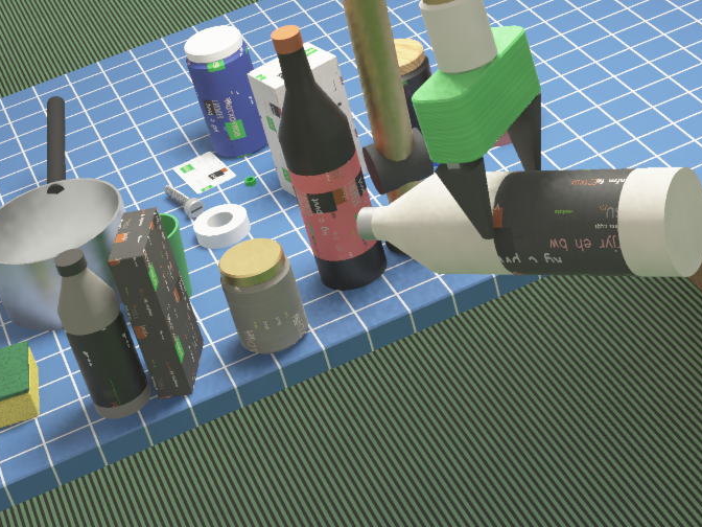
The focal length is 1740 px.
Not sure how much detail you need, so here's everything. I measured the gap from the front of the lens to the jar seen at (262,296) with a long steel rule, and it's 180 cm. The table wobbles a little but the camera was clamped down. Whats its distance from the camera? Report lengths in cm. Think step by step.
Depth = 180.0 cm, as given
Answer: 180.0 cm
